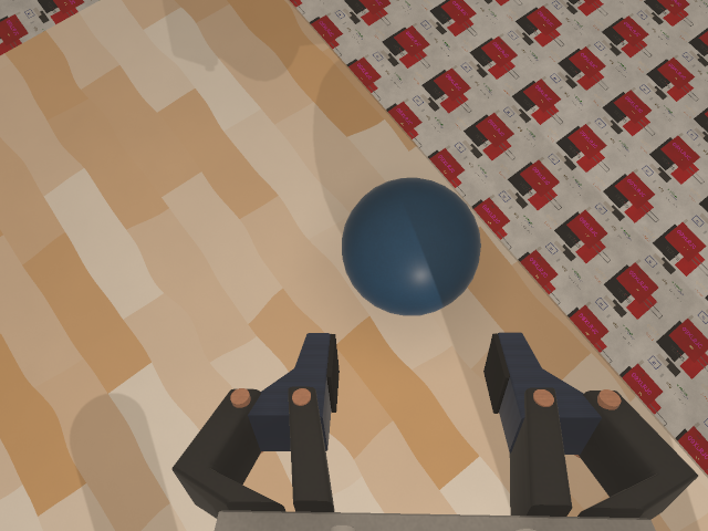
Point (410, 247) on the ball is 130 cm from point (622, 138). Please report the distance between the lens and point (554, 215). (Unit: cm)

114.9 cm.

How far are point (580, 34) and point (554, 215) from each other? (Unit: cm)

58.1 cm.

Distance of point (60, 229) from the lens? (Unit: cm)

24.6 cm.

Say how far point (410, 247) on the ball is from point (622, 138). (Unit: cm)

130 cm.

